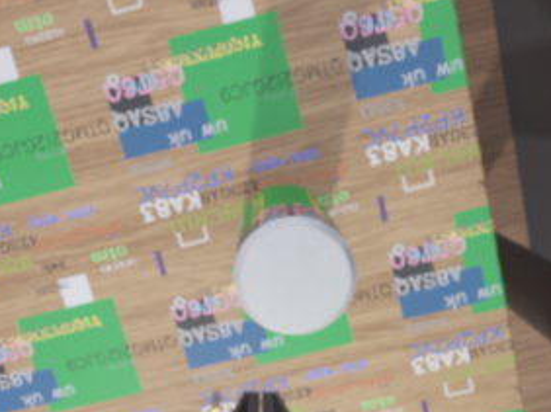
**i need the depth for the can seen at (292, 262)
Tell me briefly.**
It's roughly 10 inches from the lens.

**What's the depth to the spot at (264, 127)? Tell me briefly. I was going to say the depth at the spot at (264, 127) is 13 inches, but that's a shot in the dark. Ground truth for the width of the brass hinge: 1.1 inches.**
14.1 inches from the camera.

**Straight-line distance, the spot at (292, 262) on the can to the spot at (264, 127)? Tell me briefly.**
It's about 5.5 inches.

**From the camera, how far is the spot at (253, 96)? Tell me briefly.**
The spot at (253, 96) sits about 14 inches away.

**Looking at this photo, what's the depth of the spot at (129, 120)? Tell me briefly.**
Roughly 14 inches.

